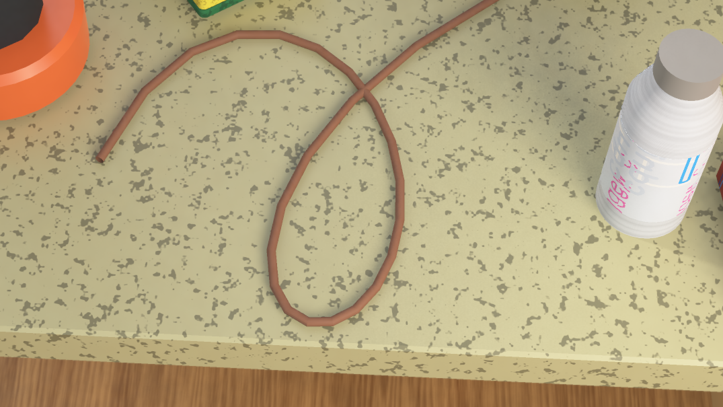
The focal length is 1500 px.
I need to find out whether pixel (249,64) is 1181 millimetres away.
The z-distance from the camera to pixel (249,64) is 789 millimetres.
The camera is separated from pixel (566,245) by 736 millimetres.
